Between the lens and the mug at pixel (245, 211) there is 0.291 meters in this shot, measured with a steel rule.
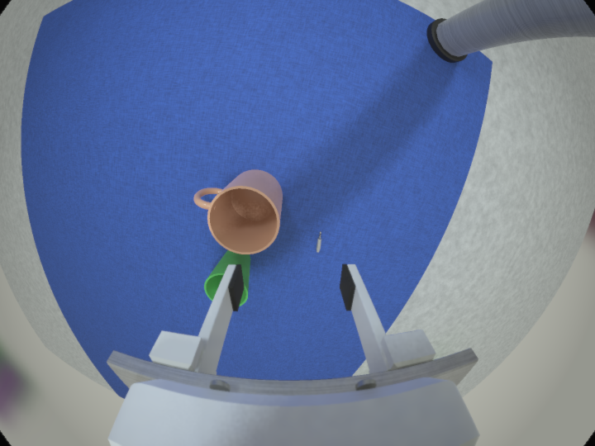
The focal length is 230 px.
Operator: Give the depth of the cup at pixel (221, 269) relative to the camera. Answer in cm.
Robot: 24.9 centimetres
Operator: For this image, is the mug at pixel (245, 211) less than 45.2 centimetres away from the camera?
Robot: Yes
